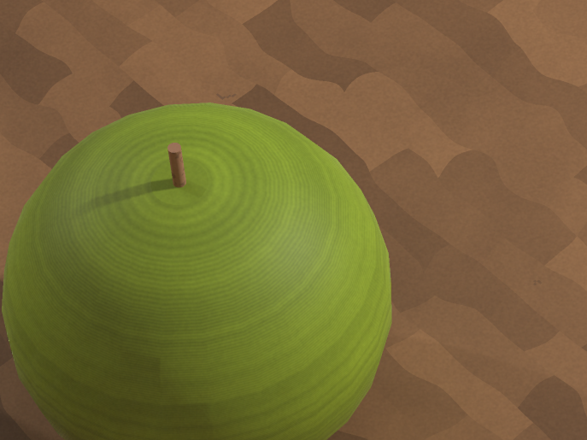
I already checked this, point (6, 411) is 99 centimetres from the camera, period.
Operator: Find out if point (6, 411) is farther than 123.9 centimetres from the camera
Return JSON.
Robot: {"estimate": false}
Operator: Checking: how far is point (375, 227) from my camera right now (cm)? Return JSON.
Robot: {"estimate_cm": 94}
